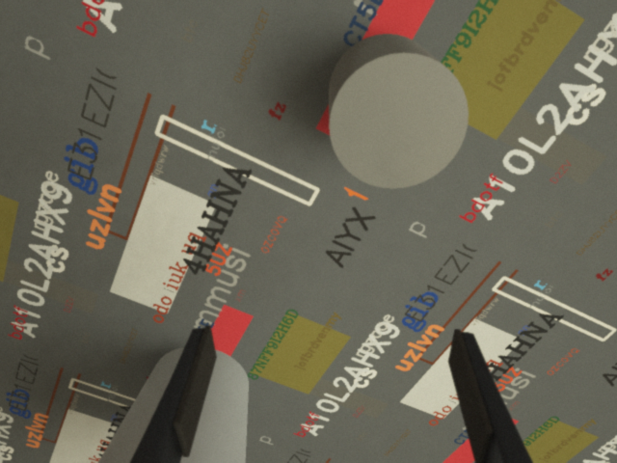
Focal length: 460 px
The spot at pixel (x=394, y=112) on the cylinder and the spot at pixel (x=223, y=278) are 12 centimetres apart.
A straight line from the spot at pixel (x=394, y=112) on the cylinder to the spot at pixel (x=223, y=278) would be 12 centimetres long.
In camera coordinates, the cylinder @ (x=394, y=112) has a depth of 13 centimetres.
